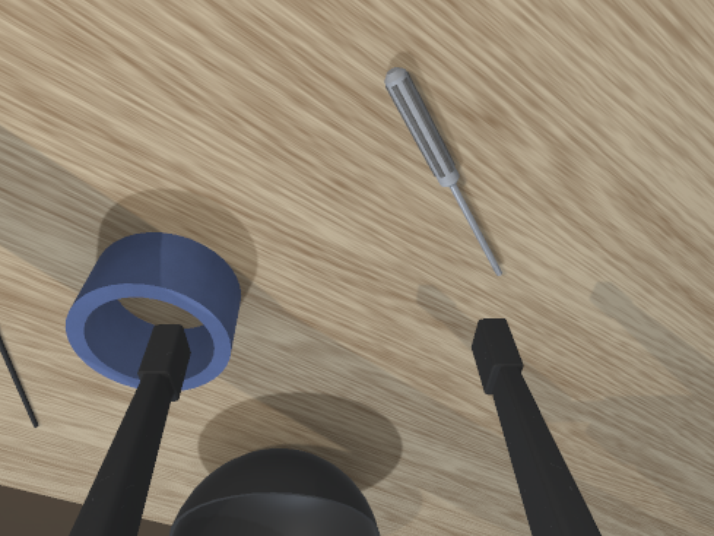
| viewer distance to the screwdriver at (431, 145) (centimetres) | 26.2 |
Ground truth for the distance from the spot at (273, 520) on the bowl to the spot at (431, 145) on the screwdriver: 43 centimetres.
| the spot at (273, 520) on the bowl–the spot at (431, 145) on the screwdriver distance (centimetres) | 43 |
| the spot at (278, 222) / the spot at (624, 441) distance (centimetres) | 40 |
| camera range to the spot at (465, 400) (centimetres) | 42.4 |
